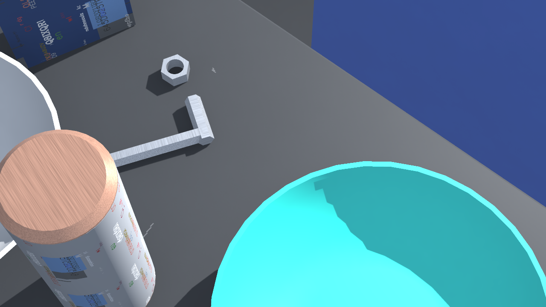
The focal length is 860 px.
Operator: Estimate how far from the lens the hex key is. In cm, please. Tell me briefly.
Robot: Close to 51 cm.
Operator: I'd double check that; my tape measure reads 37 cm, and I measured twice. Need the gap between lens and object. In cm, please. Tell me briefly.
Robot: The depth is 37 cm.
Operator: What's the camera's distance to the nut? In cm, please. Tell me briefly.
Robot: That's 39 cm.
